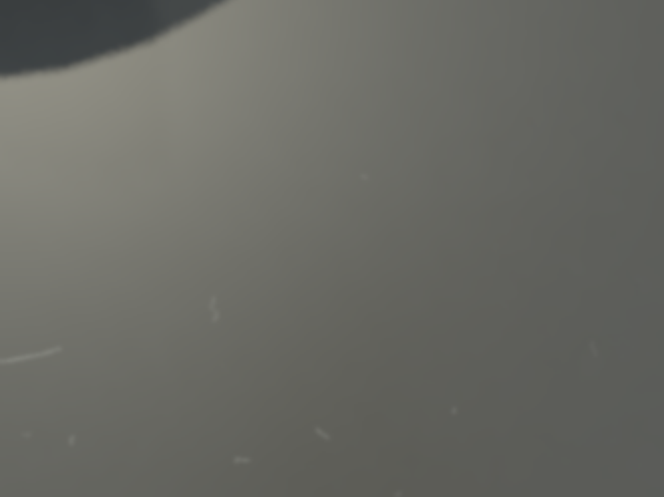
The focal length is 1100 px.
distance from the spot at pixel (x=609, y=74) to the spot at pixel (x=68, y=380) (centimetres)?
10.9
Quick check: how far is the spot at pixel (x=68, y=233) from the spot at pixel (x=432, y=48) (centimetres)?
7.1
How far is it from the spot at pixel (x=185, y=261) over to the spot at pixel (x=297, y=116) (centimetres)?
3.2
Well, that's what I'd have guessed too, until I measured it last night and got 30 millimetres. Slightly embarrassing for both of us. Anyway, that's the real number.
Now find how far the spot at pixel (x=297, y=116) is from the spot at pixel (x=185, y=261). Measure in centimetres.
3
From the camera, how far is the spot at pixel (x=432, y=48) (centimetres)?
17.5
